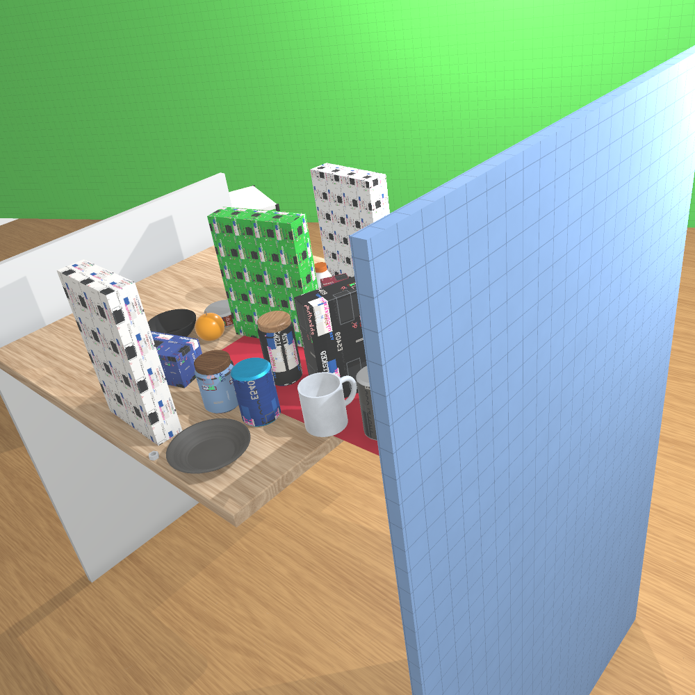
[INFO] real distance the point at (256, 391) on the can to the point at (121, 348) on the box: 242 mm.
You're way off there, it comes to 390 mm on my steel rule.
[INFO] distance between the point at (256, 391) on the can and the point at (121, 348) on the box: 390 mm.
